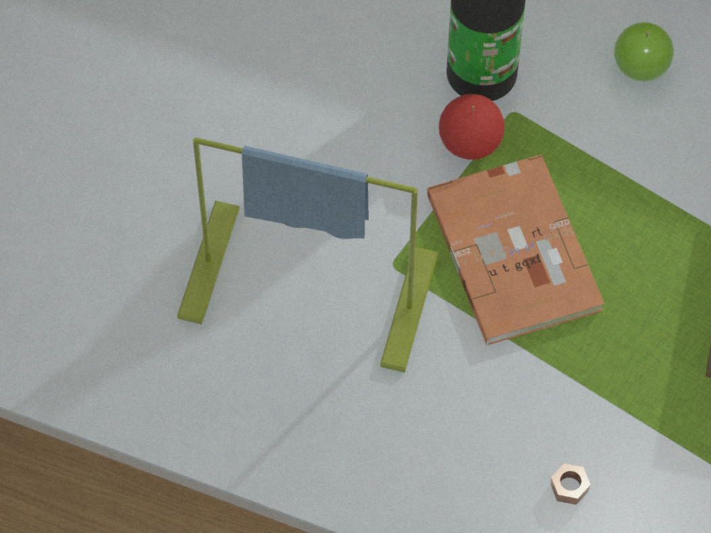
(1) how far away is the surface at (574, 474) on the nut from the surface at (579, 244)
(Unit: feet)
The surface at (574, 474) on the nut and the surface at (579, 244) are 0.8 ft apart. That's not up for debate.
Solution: 0.8 ft
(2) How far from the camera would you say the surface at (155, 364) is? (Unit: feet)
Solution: The camera is 8.1 ft from the surface at (155, 364).
